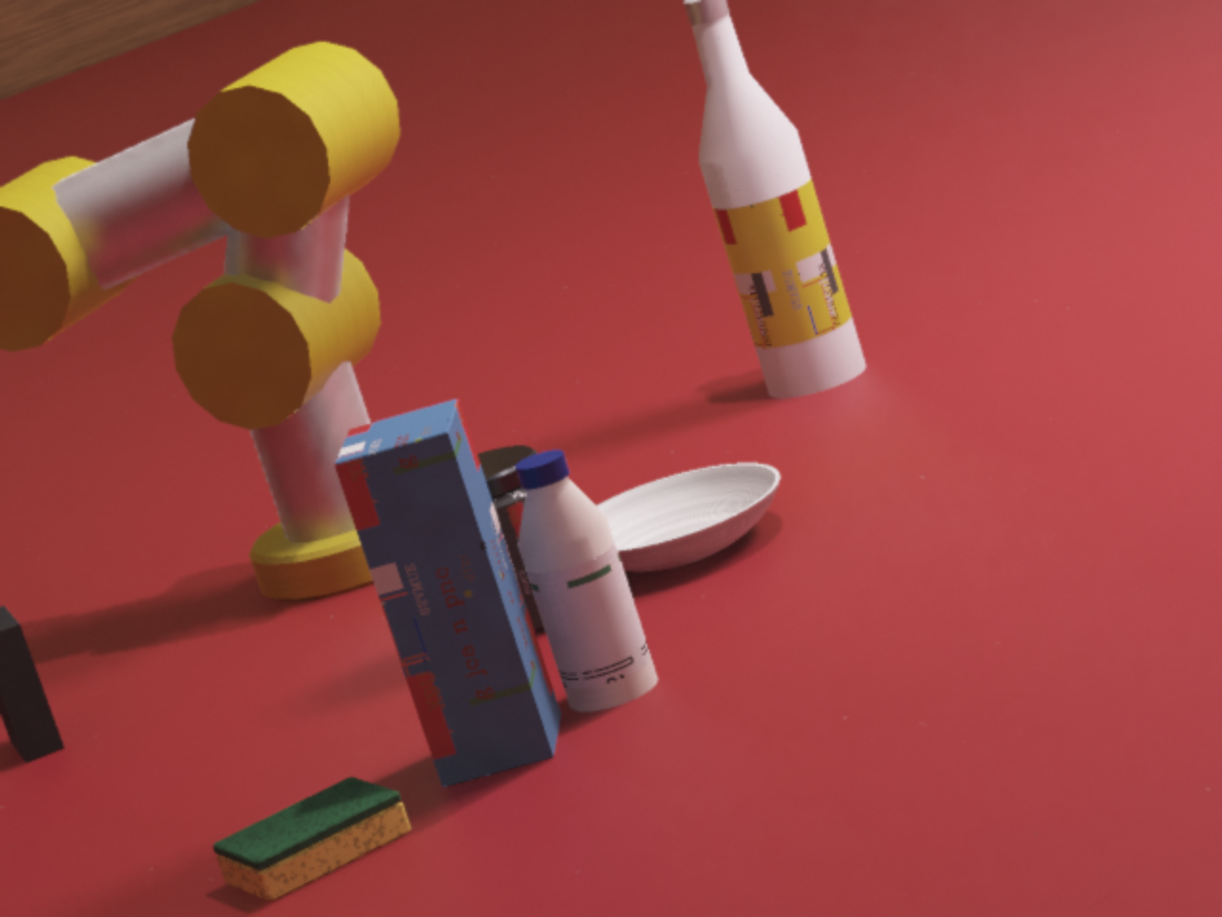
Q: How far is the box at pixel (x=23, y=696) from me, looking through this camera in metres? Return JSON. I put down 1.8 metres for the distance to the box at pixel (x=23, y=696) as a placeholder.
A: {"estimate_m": 2.47}
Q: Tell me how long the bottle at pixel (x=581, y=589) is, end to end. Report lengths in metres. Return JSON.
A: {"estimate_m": 0.16}
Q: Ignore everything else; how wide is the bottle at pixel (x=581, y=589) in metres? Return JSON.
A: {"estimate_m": 0.06}
